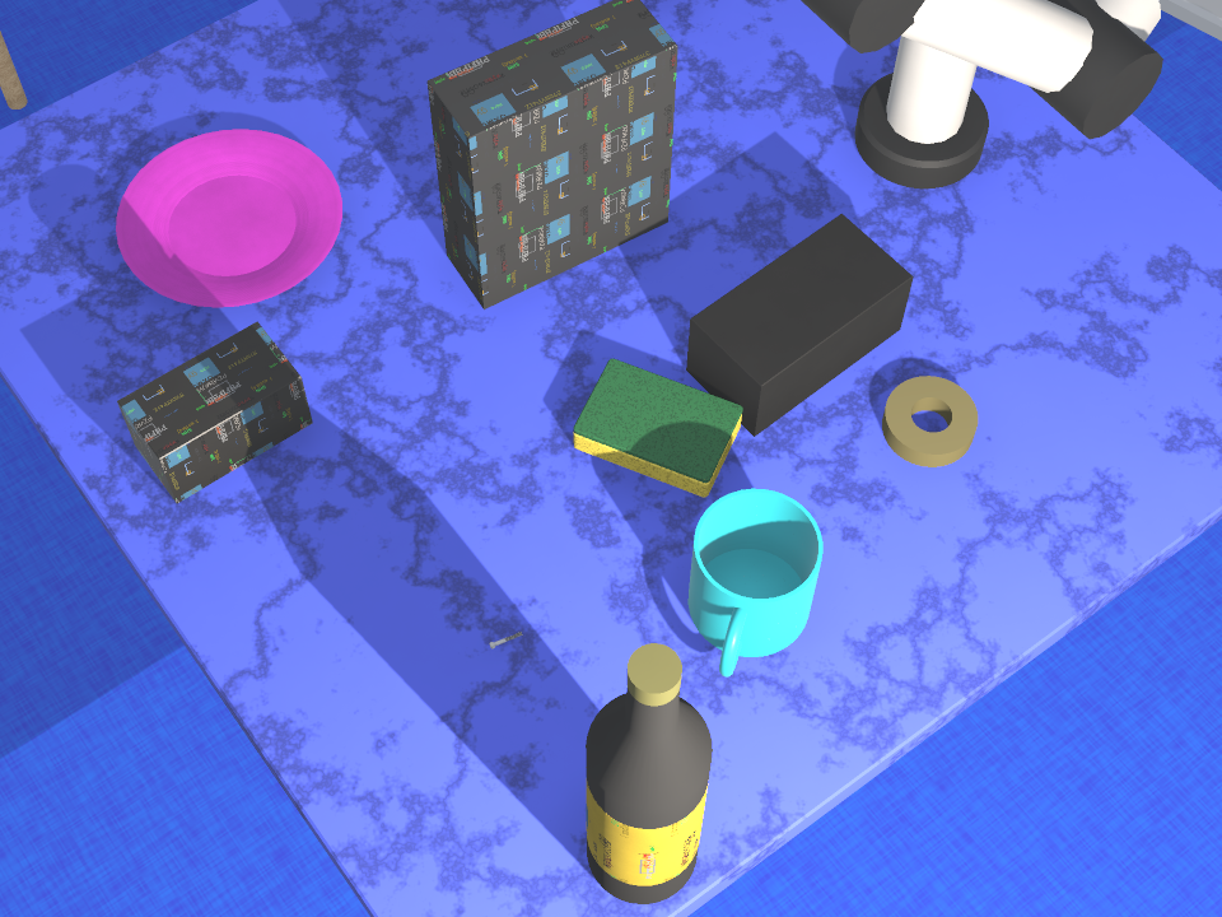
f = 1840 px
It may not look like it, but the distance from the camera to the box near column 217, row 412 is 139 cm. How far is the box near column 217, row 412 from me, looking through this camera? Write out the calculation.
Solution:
Depth ~ 139.0 cm (from the question)
So the depth is 139.0 cm.
